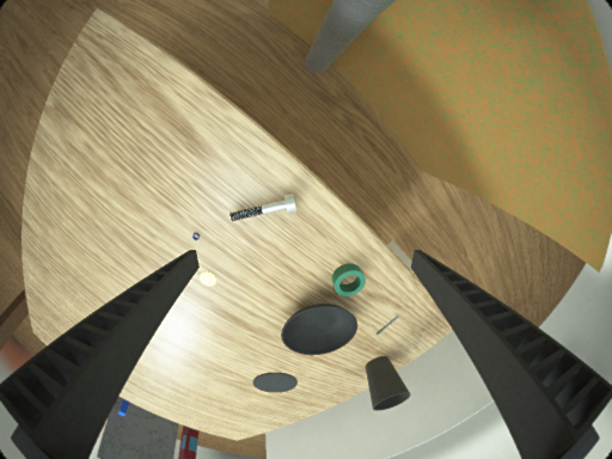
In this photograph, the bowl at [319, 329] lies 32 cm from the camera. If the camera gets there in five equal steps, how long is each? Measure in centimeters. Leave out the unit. 6.4
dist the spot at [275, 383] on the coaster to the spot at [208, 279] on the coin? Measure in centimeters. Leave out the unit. 26.7
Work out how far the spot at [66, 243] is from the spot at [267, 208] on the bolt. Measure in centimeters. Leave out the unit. 32.1
